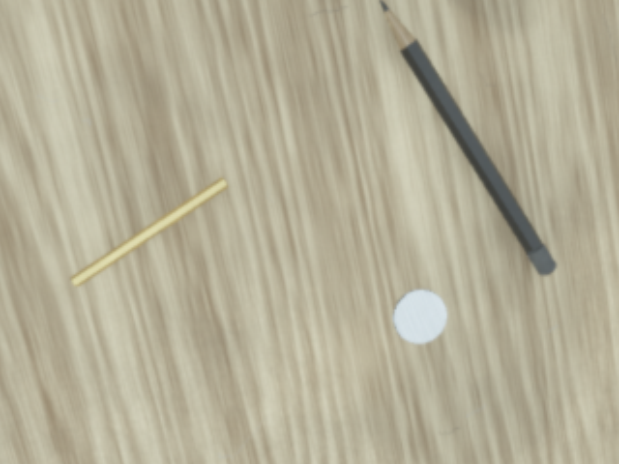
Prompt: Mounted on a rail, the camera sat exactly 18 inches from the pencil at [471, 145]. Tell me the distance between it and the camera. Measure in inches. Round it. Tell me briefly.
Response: No need to estimate: it's 18 inches.

